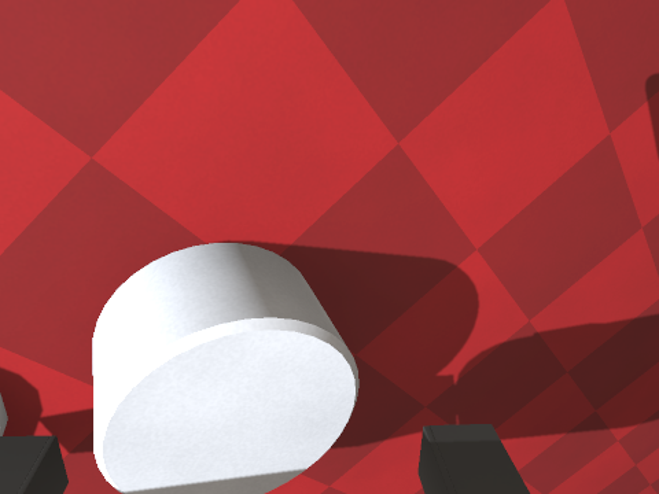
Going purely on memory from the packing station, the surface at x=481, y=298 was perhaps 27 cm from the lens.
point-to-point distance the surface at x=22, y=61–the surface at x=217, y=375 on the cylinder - 6.1 cm
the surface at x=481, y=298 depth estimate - 15.1 cm
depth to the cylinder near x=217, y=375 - 8.5 cm
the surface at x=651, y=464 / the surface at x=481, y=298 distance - 22.2 cm
